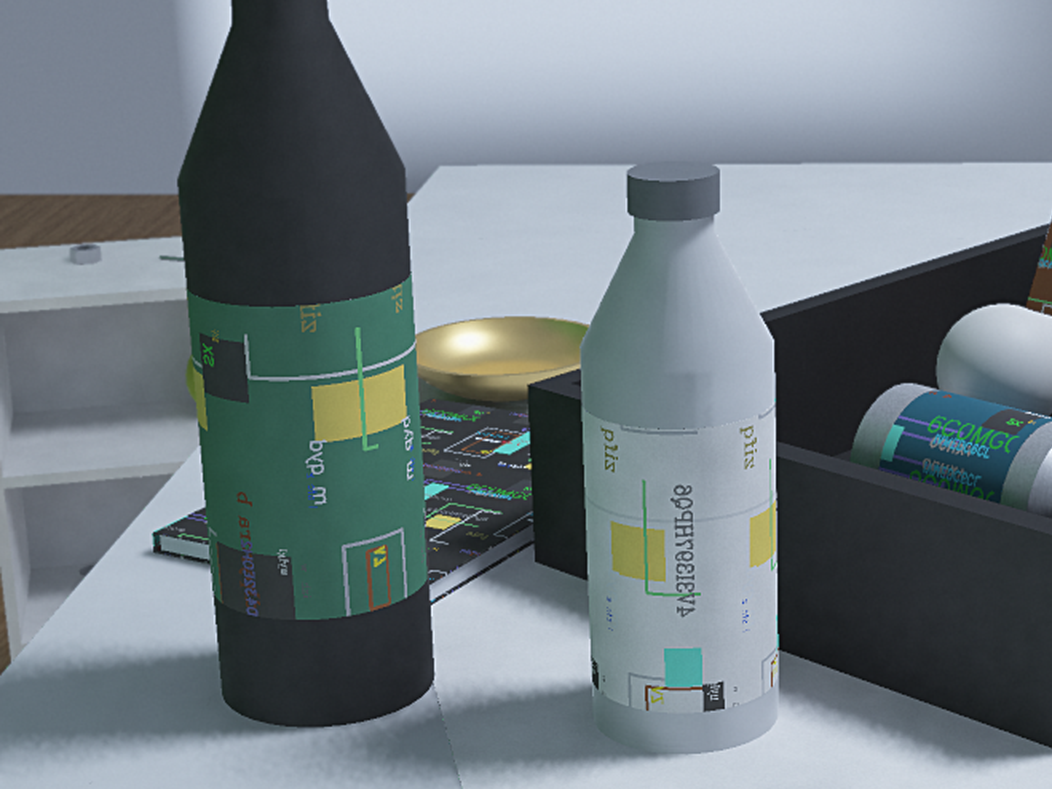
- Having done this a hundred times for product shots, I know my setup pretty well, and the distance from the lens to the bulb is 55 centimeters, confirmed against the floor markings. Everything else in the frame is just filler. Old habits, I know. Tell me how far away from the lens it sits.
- 55 centimeters
